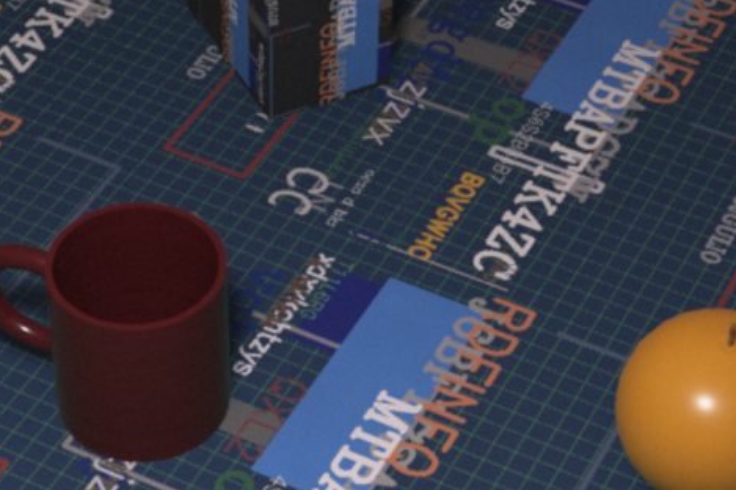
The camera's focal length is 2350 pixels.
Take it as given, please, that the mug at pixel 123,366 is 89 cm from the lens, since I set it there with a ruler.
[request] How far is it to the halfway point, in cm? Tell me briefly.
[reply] Going by the figure you gave, it's 44.5 cm.
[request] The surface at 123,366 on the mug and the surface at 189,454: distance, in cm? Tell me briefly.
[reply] Straight line: 6 cm.
